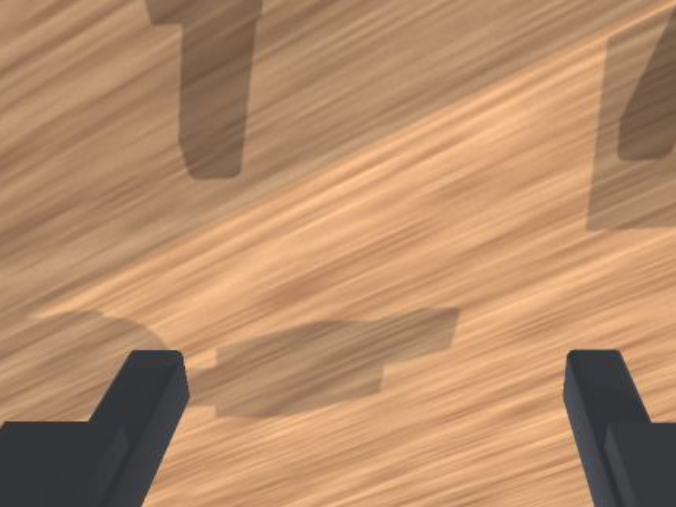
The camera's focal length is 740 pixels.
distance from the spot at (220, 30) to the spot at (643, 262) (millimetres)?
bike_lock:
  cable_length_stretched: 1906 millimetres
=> 126 millimetres
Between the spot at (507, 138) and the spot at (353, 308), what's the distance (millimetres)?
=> 68 millimetres
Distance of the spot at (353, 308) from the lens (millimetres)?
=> 215 millimetres
